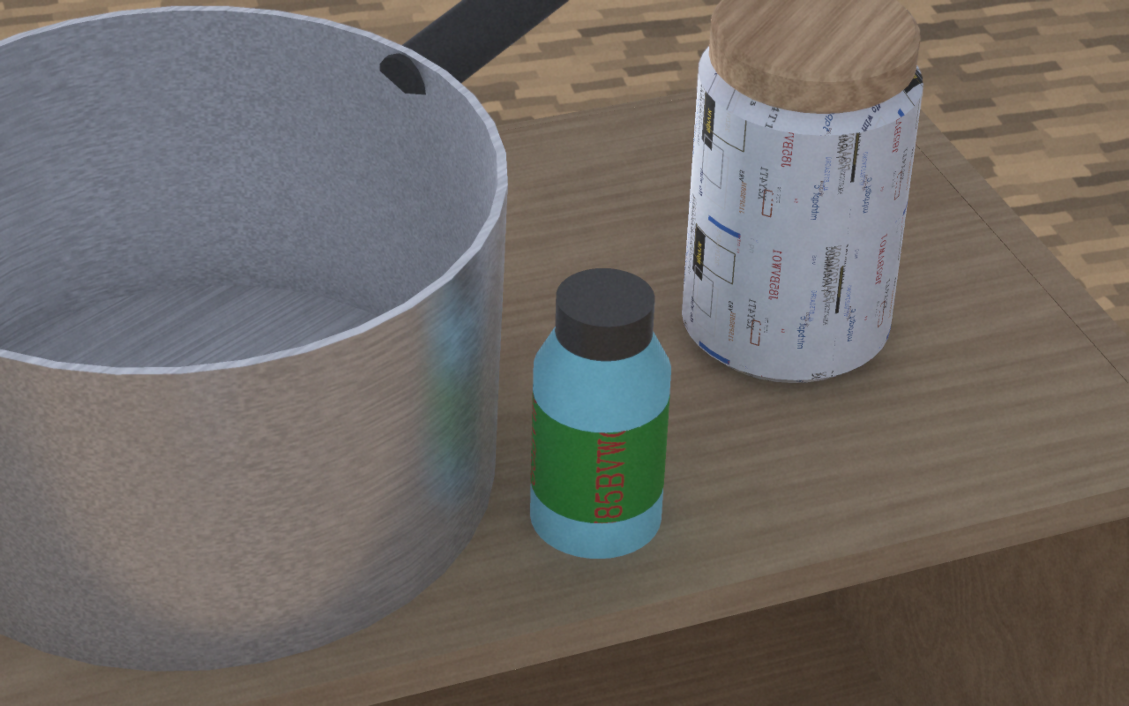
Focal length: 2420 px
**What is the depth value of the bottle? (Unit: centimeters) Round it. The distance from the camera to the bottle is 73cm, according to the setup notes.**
73cm

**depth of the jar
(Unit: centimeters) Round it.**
Approximately 78cm

